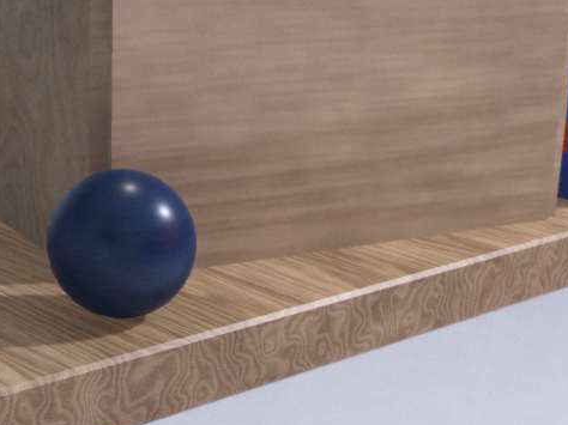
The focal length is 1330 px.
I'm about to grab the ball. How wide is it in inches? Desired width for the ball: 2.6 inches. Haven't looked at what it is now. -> about 2.2 inches
